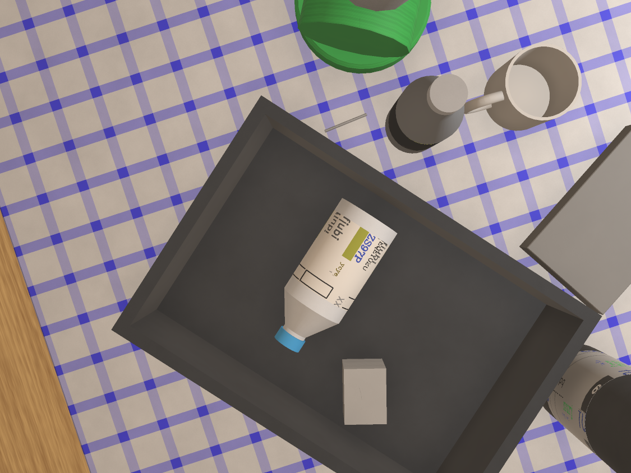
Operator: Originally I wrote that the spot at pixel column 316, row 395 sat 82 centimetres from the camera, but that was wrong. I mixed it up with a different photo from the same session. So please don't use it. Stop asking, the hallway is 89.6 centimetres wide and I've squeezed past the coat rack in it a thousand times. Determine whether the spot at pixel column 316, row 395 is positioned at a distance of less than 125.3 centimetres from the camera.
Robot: yes
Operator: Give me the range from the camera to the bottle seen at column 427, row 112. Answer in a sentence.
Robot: The distance from the camera to the bottle seen at column 427, row 112 is 63.5 centimetres.
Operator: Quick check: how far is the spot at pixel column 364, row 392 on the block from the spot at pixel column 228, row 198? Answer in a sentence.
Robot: The Euclidean distance from the spot at pixel column 364, row 392 on the block to the spot at pixel column 228, row 198 measures 25.2 centimetres.
